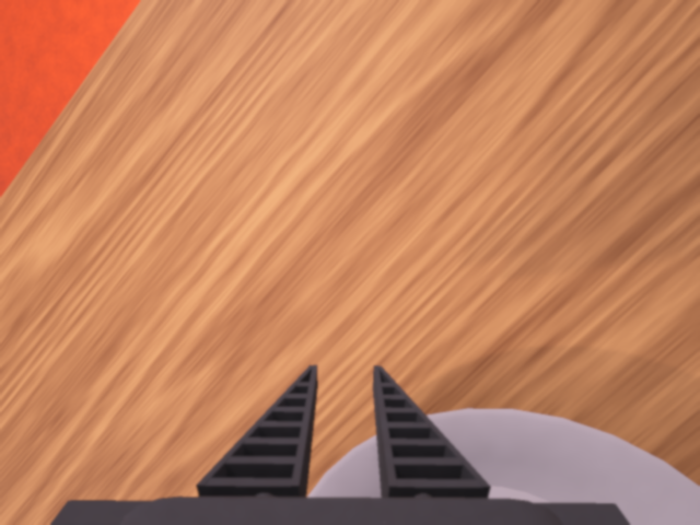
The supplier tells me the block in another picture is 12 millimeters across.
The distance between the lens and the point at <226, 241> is 191 millimeters.
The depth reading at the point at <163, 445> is 198 millimeters.
